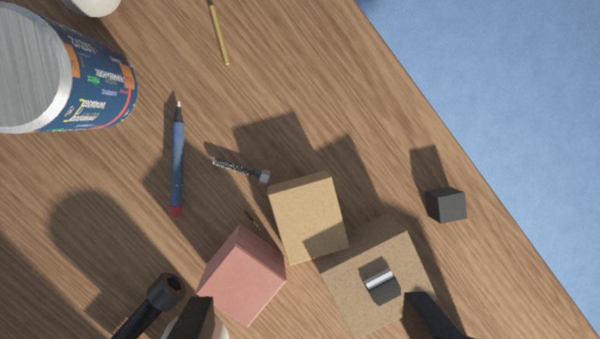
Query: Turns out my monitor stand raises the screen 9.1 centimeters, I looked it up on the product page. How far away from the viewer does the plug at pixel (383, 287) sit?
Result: Its depth is about 28.3 centimeters.
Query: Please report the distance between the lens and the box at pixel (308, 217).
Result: Somewhere near 29.1 centimeters.
